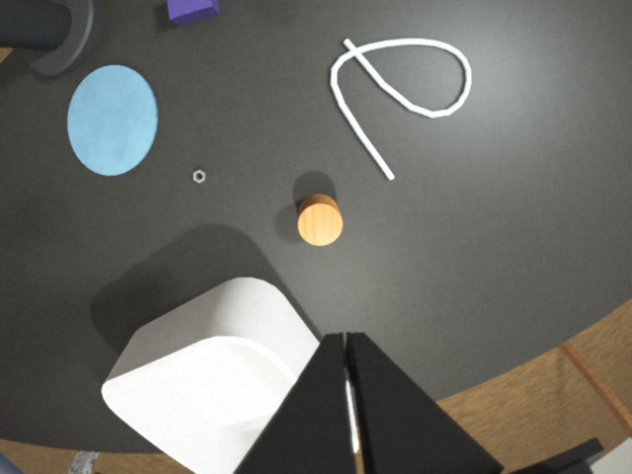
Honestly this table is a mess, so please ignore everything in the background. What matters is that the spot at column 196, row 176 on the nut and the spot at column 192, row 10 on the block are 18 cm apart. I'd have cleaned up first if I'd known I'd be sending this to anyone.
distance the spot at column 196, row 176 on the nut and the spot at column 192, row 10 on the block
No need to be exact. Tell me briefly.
It comes to 18 cm.

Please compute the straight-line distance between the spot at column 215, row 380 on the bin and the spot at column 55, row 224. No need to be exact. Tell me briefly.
Straight line: 34 cm.

